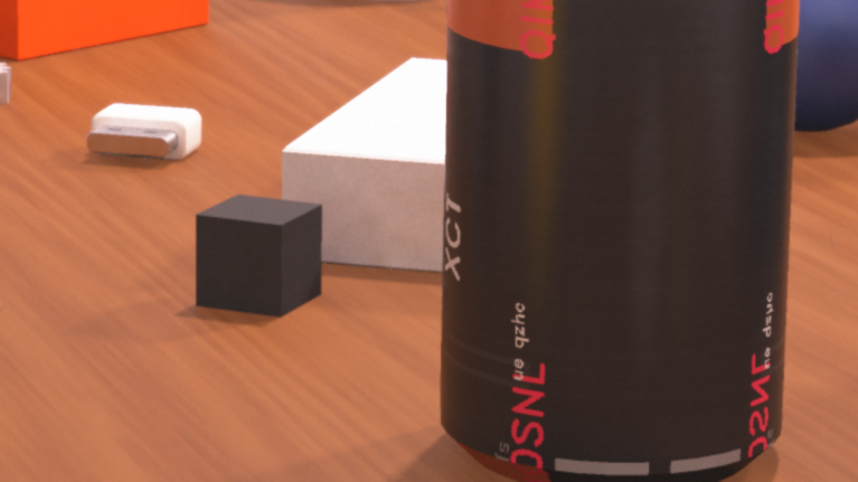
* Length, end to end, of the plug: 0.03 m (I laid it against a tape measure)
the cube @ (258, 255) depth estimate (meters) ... 0.76
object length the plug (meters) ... 0.03
